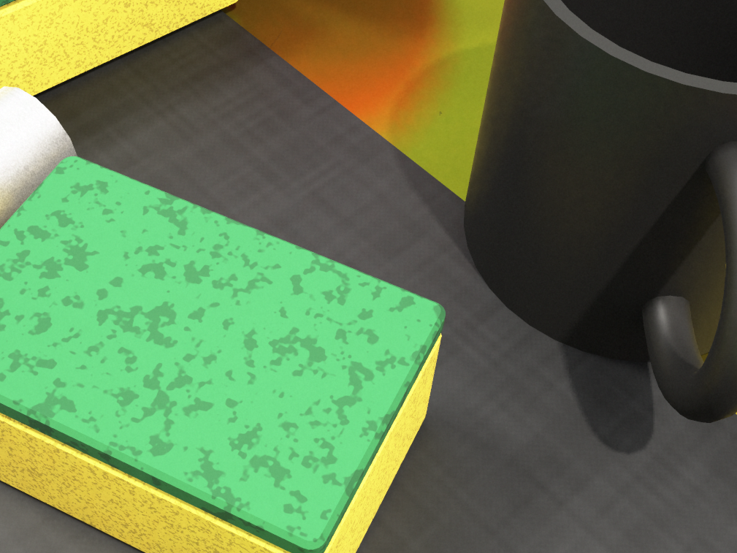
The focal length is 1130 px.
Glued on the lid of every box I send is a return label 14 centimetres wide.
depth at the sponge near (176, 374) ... 20 centimetres.
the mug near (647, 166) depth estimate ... 21 centimetres.
